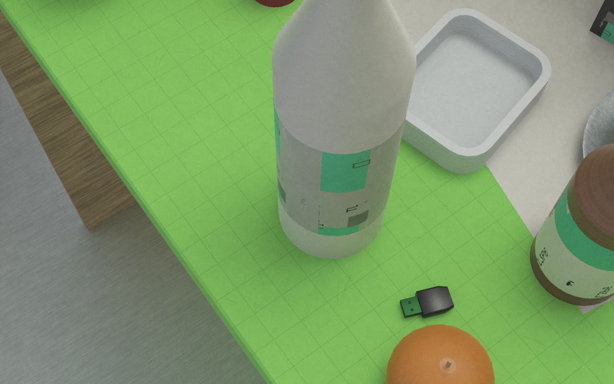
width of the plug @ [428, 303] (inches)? 0.8in.
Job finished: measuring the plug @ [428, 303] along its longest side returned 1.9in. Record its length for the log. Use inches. 1.9in.
